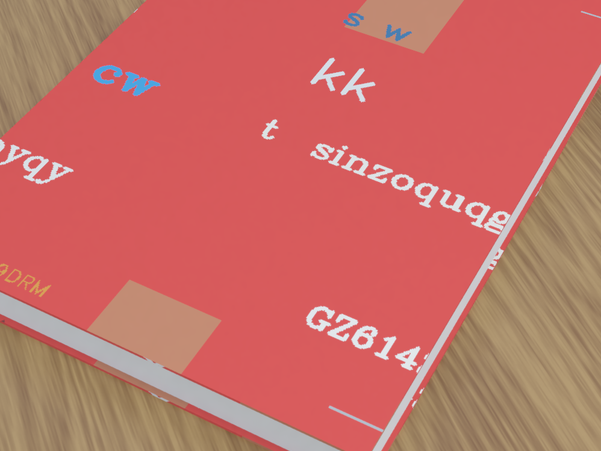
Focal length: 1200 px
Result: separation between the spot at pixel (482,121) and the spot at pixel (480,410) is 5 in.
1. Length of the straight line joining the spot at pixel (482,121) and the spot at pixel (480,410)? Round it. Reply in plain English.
You said it's 5 in.
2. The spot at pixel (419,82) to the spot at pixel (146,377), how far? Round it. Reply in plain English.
I get 7 in.
